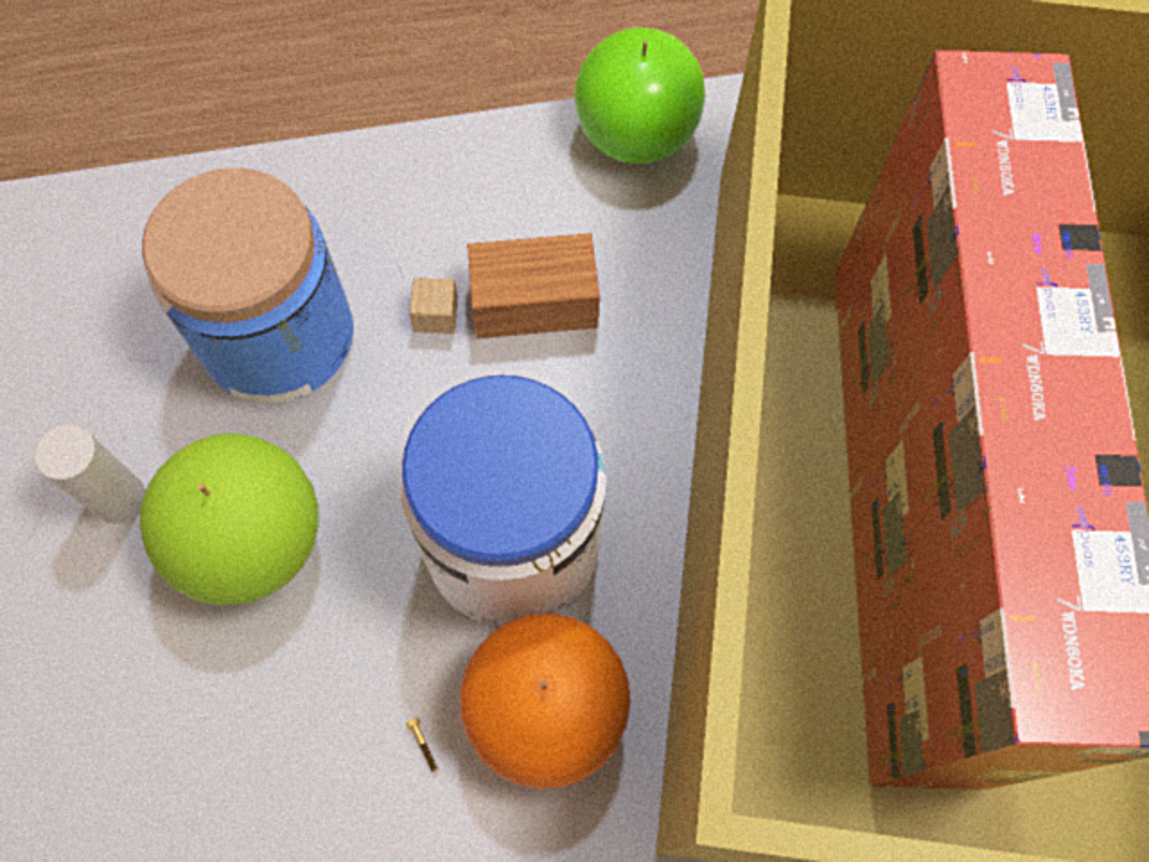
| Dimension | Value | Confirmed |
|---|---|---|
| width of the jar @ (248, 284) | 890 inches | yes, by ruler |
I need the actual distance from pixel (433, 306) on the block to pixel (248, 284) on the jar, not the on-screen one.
About 4.6 inches

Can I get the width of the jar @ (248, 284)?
About 3.2 inches, going by the photo. Is 890 inches a typo?

